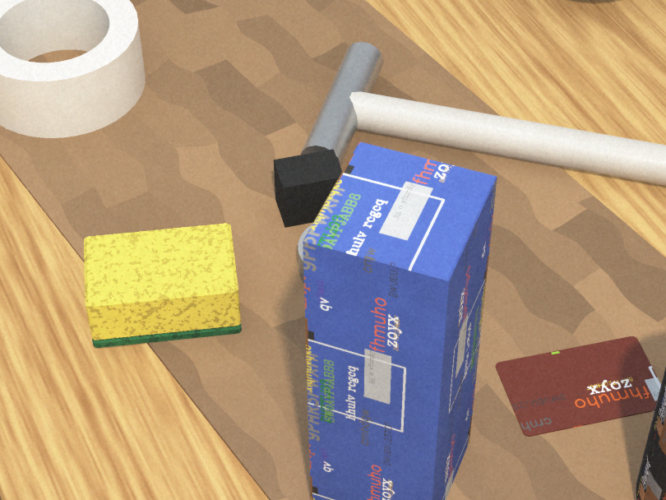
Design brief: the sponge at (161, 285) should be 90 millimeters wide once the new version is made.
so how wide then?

85 millimeters or so.

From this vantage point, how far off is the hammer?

That's 927 millimeters.

